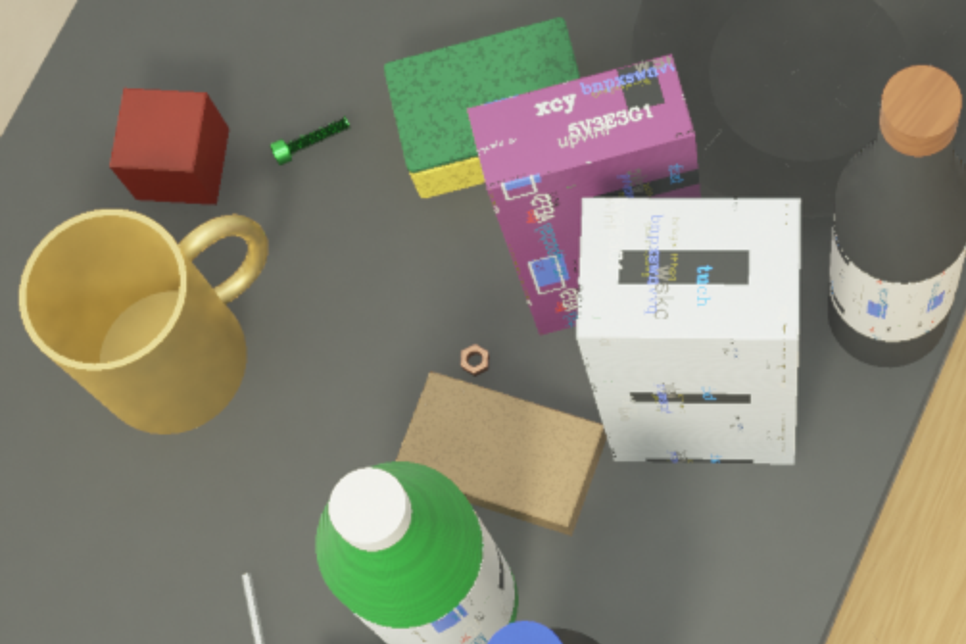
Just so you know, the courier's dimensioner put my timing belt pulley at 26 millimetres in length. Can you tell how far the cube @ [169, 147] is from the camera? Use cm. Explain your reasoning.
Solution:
True size ≈ 5.7 cm
Endpoints: (114, 141), (225, 151)
Size in the image = sqrt((225 - 114)^2 + (151 - 141)^2) = 111 px
Focal length ≈ 1910 px
Depth = focal length * true size / size in the image = 1910 * 5.7 / 111 = 98.1 cm
